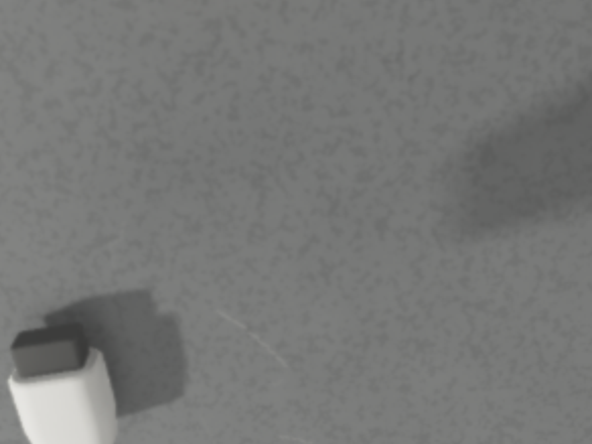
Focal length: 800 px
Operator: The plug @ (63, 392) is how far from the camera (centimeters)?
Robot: 13.6
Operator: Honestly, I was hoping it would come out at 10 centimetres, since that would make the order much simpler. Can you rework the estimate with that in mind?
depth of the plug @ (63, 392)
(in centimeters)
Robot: 13.6
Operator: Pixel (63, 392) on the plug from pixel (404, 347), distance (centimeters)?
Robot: 6.3
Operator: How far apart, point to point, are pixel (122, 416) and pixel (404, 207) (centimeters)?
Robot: 6.7
